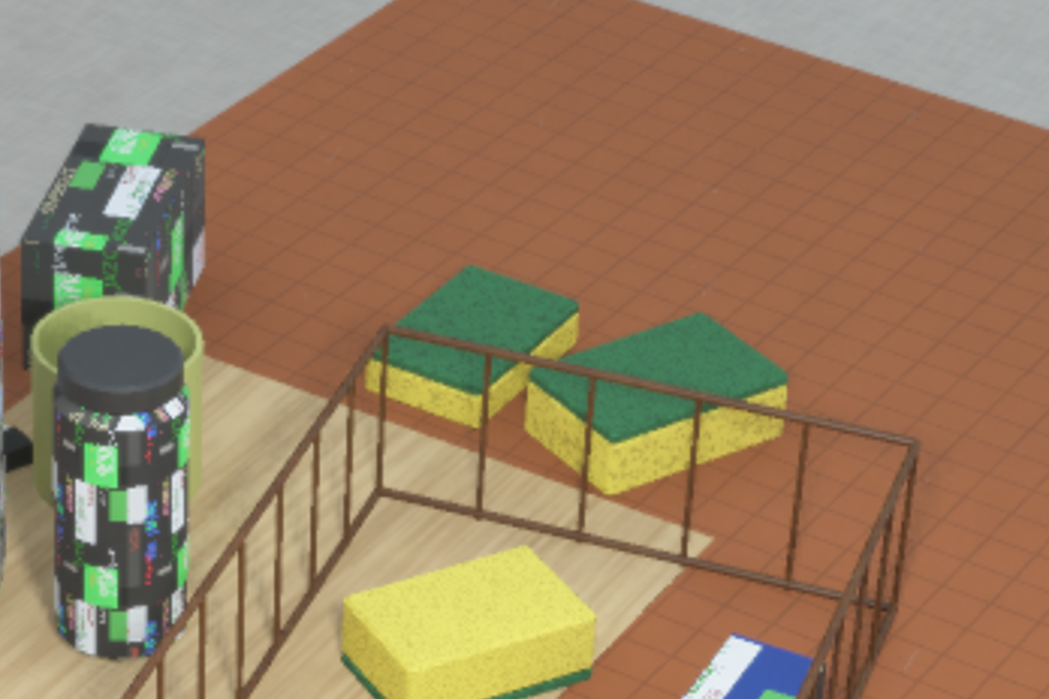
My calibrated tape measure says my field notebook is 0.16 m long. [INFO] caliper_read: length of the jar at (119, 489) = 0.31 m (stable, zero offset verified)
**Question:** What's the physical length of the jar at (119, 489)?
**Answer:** 0.31 m

